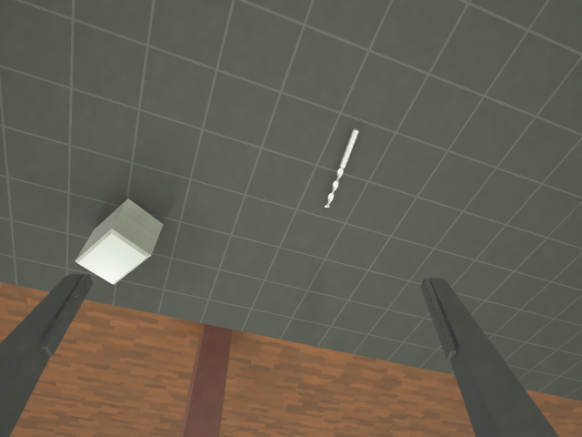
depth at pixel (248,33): 0.169 m
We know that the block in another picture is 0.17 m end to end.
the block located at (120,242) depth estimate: 0.2 m
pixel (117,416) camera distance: 2.213 m
